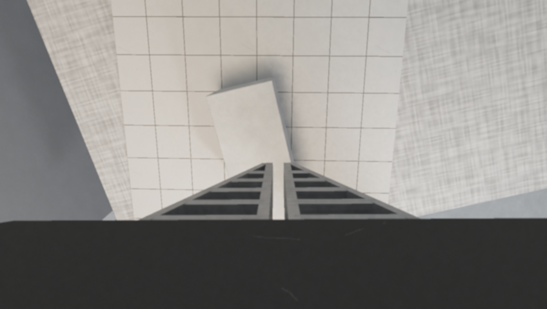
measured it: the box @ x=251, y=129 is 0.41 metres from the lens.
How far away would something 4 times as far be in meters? 1.64
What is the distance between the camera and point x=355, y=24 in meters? 0.45
